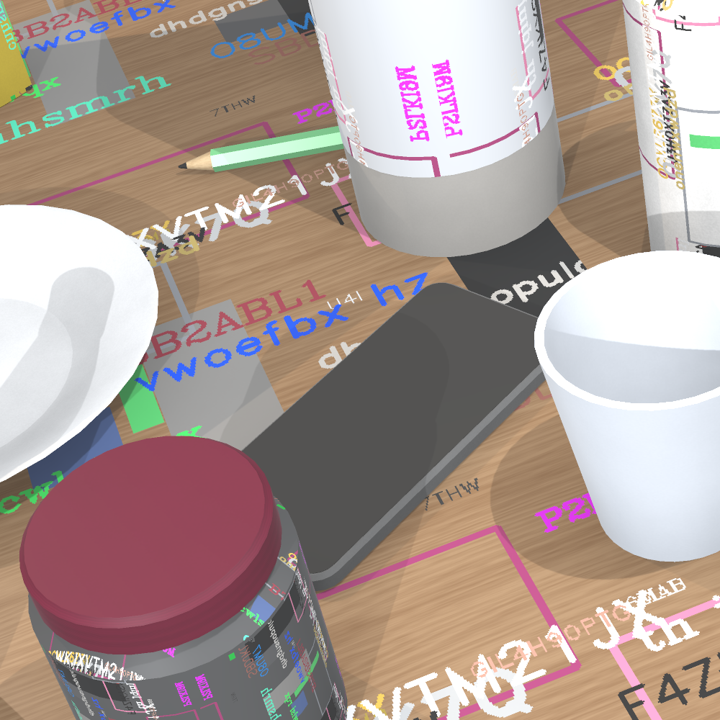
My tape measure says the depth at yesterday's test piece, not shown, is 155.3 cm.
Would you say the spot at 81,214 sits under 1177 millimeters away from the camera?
yes
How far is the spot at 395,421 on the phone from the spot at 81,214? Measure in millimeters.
Between the spot at 395,421 on the phone and the spot at 81,214, the distance is 192 millimeters.
